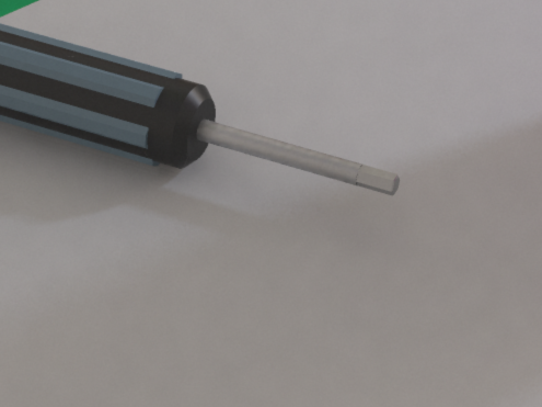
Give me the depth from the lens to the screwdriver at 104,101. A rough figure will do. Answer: Approximately 59 centimeters.
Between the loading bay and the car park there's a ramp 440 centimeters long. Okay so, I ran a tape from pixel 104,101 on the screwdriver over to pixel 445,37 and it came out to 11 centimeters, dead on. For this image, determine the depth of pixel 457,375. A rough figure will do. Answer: That's 53 centimeters.
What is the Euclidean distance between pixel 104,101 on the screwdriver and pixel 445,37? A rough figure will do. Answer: You said it's 11 centimeters.
